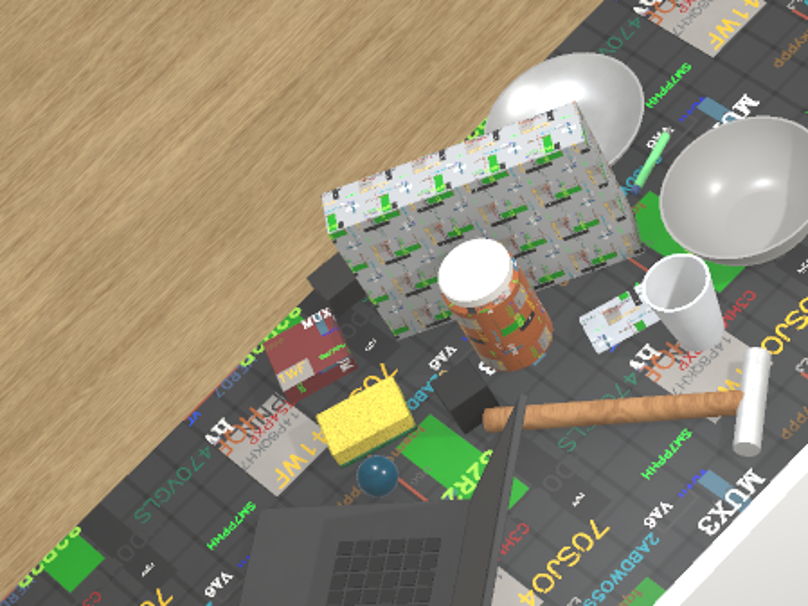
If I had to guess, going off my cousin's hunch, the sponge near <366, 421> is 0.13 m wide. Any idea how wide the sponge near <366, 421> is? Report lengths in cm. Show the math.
Distance from the camera ≈ 328.0 cm
Edge pixels: (352, 396), (380, 448)
Size in the image = √((380 − 352)² + (448 − 396)²) = 59 px
Focal length ≈ 3200 px
Physical size = distance from the camera × size in the image ÷ focal length = 328.0 × 59 ÷ 3200 = 6.0 cm
